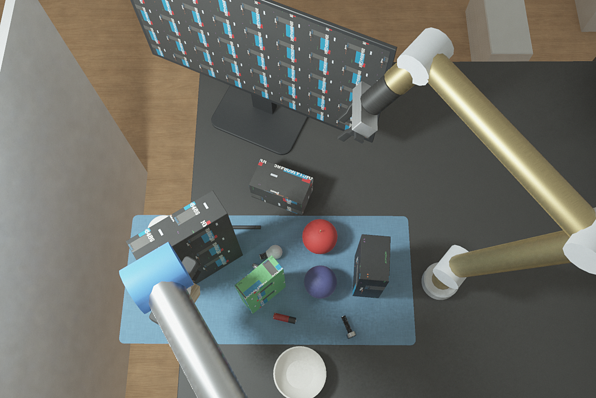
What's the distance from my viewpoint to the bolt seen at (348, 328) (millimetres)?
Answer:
1257 millimeters
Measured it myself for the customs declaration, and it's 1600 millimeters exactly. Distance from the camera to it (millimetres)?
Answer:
1600 millimeters
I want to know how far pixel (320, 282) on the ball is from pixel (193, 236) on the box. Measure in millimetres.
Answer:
407 millimeters
